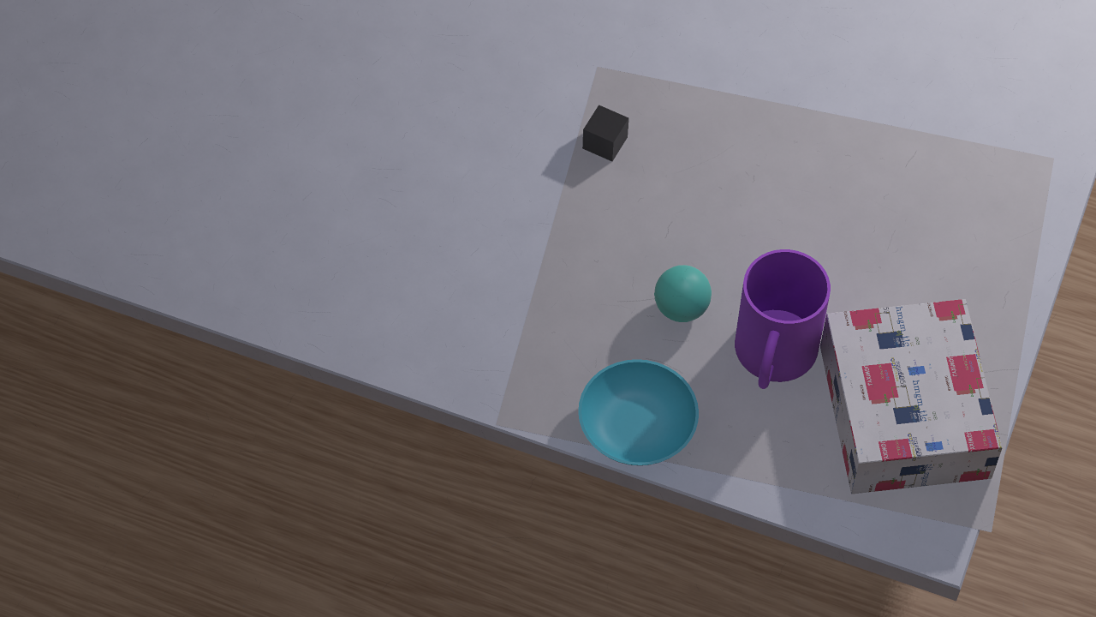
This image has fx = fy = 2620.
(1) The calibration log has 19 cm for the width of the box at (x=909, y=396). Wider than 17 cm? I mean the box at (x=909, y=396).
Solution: yes
